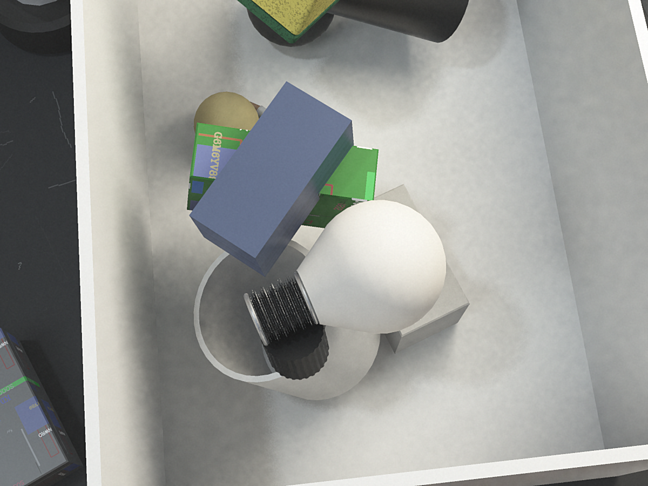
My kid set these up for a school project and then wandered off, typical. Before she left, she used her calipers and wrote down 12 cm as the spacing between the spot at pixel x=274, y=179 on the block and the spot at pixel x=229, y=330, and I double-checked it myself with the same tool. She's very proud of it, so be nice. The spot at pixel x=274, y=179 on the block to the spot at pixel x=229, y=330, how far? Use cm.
12 cm.
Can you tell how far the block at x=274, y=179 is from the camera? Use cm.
42.4 cm.
